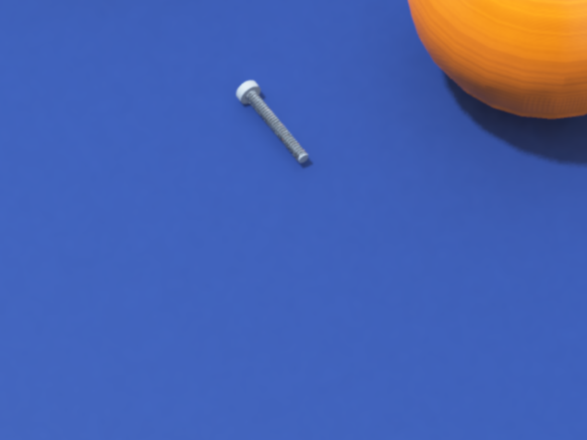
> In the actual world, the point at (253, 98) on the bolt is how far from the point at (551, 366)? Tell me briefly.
Roughly 10 cm.
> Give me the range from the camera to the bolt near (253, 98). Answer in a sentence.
I'd say 62.8 cm.
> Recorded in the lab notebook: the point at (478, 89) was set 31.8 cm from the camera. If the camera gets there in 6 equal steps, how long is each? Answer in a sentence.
It works out to 5.3 cm.
